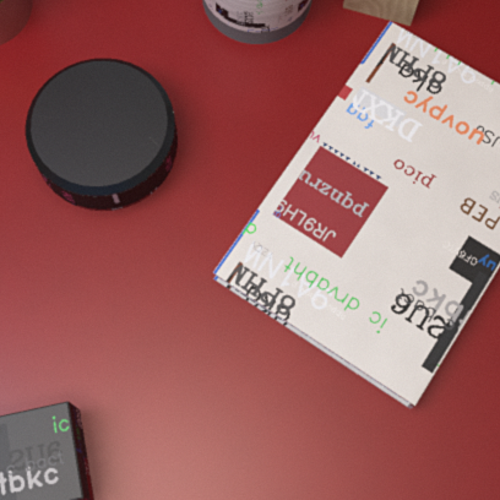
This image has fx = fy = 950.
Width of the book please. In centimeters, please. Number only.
12.9
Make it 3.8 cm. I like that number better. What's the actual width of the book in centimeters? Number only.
12.9
